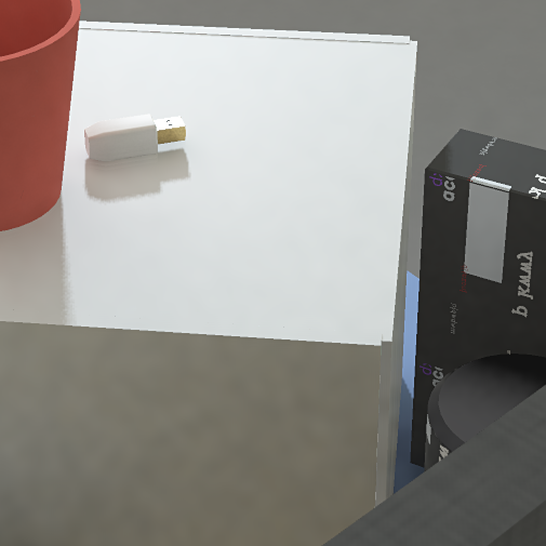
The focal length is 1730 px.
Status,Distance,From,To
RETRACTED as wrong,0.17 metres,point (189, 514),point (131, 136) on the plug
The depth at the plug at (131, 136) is 0.68 metres.
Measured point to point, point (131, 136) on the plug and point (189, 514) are 0.15 metres apart.
